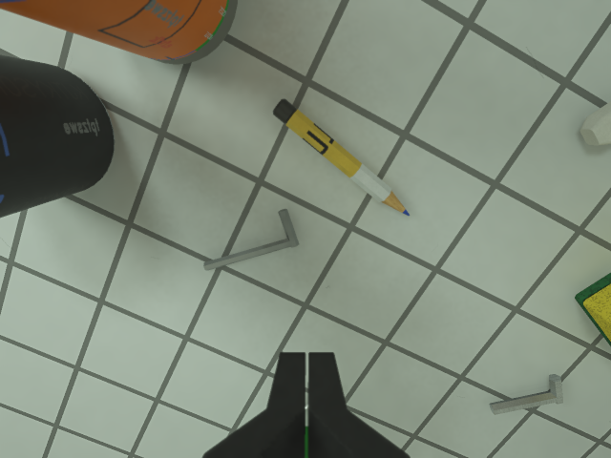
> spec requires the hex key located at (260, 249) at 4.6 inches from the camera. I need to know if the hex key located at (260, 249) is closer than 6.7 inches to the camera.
No
